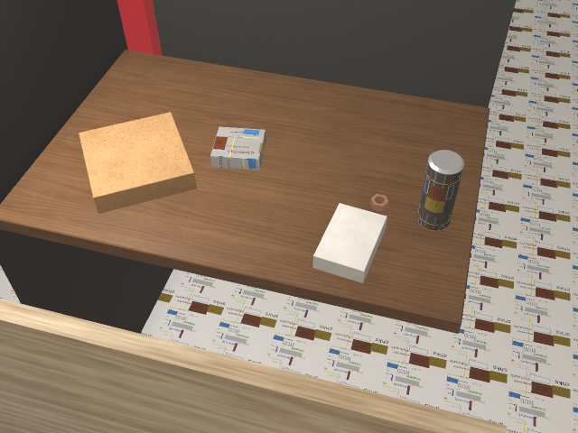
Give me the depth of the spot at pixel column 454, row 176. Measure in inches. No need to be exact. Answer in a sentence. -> It's about 38 in away.
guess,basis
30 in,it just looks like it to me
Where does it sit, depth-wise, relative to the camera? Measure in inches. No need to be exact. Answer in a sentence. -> The camera is 38 in from the spot at pixel column 454, row 176.
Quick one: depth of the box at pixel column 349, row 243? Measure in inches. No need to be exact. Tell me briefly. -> 40 in.
